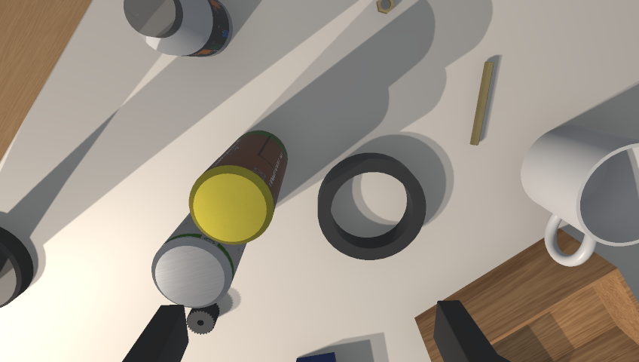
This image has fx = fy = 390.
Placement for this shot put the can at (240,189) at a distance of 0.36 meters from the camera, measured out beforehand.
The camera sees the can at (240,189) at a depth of 0.36 meters.
